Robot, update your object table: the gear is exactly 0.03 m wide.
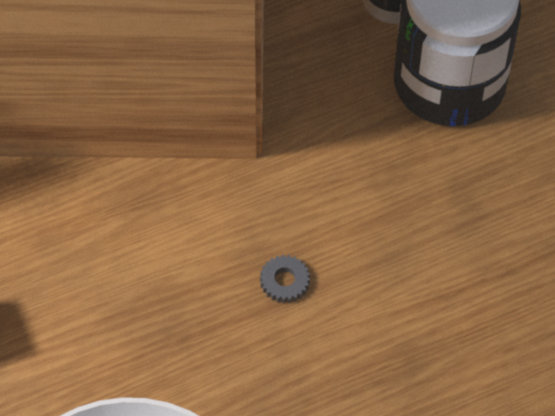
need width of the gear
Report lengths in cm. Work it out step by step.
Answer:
True size ≈ 3.0 cm (from the question)
No estimate is needed, so the answer is 3.0 cm.
